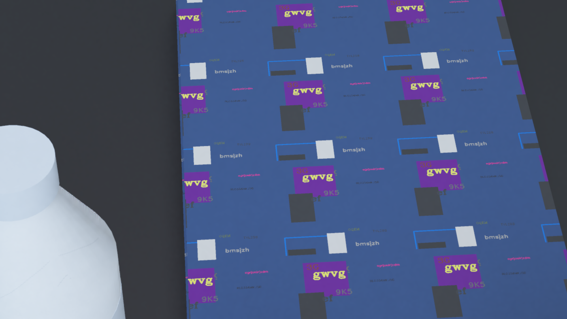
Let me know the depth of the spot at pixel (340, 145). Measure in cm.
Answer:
68.3
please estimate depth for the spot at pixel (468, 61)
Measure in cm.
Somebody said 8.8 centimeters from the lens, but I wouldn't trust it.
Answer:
72.2
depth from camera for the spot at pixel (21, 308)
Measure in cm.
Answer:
49
